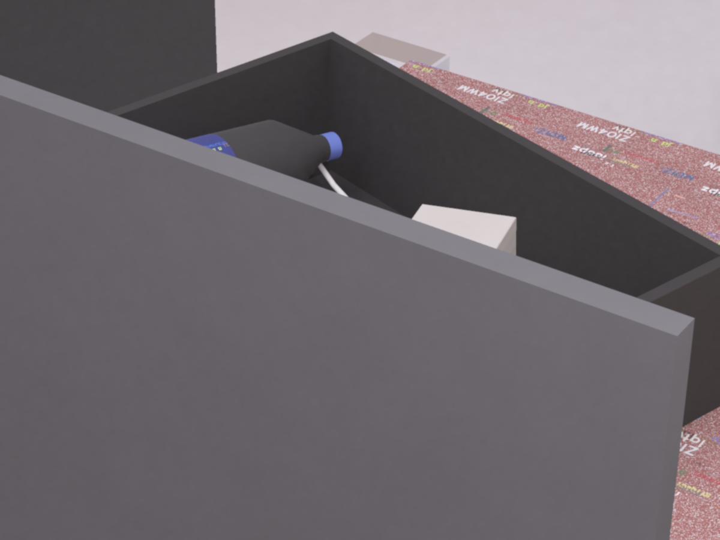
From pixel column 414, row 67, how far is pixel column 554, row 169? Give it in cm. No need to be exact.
around 58 cm
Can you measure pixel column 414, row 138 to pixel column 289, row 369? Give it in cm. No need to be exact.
around 102 cm
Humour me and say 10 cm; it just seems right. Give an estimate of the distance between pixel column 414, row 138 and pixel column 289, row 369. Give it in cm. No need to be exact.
around 102 cm
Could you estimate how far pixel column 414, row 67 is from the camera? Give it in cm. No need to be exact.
around 261 cm
